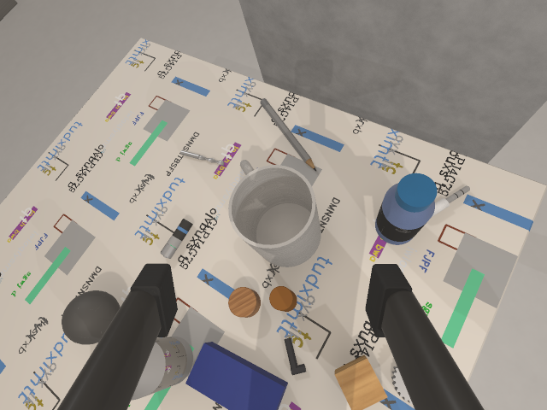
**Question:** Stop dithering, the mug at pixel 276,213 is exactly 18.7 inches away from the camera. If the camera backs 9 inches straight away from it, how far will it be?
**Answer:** 27.7 inches

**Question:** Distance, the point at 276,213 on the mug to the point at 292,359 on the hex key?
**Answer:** 7.9 inches

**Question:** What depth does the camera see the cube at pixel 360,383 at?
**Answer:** 13.6 inches

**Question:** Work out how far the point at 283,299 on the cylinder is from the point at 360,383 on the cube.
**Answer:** 4.9 inches

